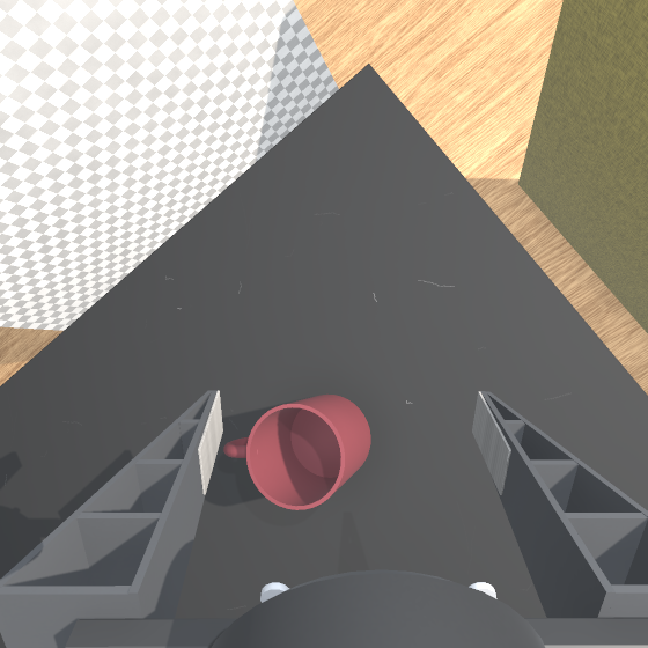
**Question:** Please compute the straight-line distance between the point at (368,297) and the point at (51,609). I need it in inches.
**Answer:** Straight line: 15.6 inches.

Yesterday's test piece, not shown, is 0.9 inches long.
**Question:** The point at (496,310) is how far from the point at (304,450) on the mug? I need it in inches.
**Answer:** I'd say 8.4 inches.

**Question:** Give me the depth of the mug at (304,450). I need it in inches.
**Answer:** 18.7 inches from the camera.

